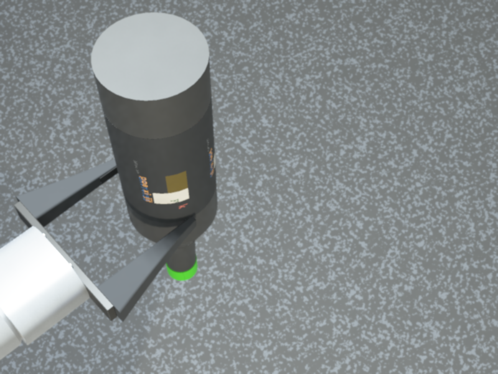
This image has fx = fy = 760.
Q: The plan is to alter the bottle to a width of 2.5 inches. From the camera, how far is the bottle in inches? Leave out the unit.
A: 19.5
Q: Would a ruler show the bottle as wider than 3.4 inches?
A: No.
